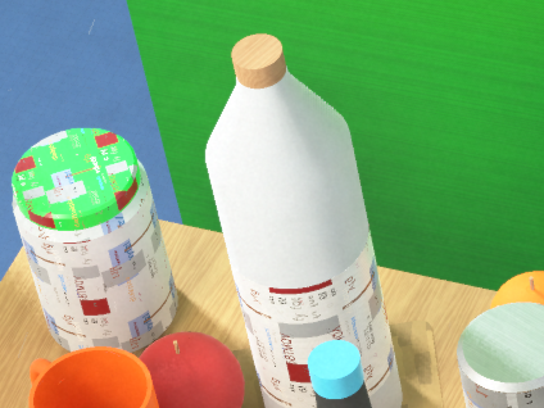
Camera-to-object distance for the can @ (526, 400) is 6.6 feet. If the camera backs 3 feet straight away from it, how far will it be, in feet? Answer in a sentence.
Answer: That would be 9.6 feet.
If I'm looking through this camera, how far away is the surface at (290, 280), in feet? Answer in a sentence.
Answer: It's 6.6 feet away.
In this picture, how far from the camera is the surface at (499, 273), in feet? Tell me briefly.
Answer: 7.9 feet.
